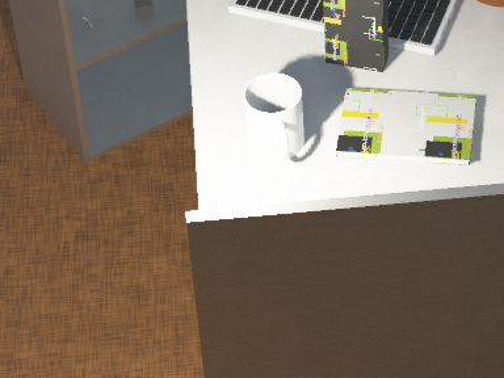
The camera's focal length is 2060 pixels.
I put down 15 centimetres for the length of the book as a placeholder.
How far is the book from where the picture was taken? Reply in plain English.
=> Along the camera's viewing axis, the book is 323 centimetres out.
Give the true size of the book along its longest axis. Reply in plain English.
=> The true length of the book, not its pixel size, is 21 centimetres.
